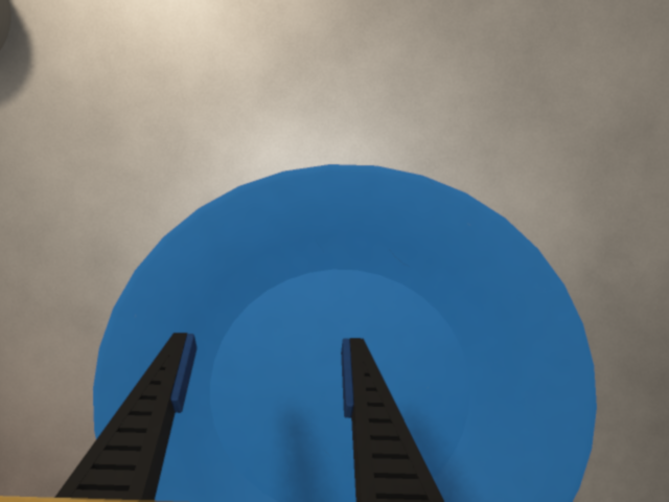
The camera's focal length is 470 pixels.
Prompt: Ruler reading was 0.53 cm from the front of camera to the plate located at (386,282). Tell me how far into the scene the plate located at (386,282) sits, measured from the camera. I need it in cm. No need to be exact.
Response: Roughly 21 cm. The 0.53 cm figure must have the wrong number or unit.

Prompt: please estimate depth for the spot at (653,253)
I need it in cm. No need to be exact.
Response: 21 cm from the camera.

